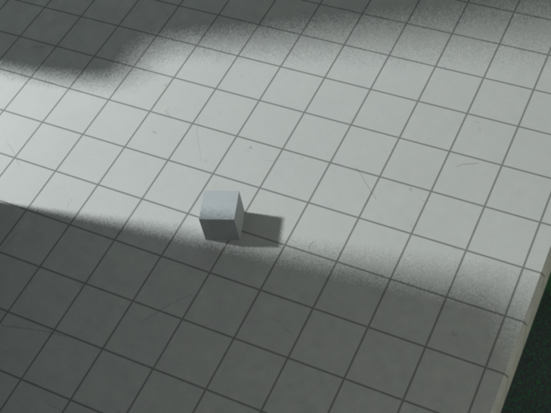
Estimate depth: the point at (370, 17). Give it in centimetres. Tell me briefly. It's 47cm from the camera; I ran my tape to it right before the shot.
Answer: 47cm, going by the figure you gave.
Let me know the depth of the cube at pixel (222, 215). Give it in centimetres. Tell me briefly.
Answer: 39cm.
